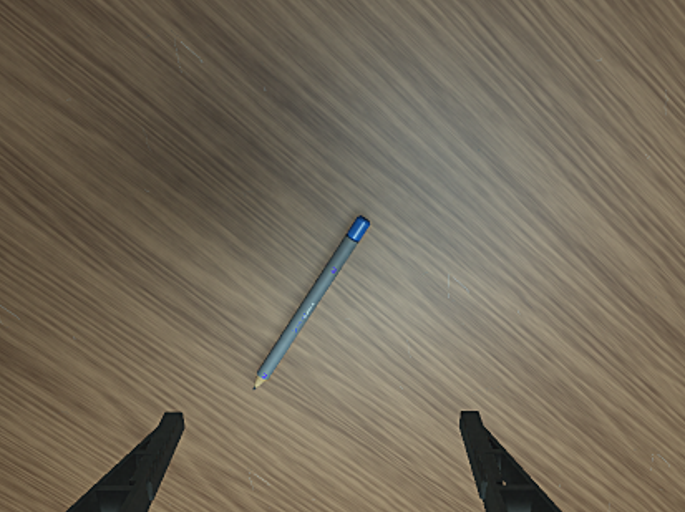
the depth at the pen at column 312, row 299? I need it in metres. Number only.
0.27
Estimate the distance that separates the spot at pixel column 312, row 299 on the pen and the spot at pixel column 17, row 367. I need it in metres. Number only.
0.181
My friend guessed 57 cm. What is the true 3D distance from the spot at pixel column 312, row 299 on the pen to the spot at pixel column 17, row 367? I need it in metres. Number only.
0.181
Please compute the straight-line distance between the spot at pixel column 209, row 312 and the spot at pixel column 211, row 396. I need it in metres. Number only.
0.056
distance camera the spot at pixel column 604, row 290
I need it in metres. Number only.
0.273
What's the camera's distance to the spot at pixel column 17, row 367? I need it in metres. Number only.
0.297
